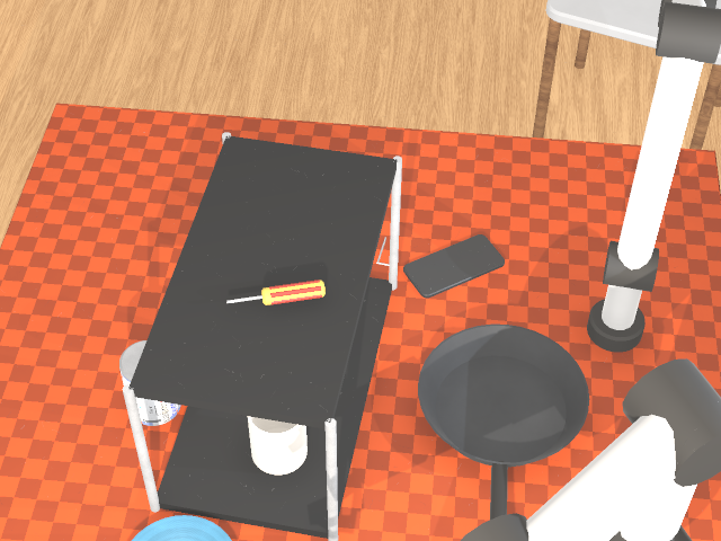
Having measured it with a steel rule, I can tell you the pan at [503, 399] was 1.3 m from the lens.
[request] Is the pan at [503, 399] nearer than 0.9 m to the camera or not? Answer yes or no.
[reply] No
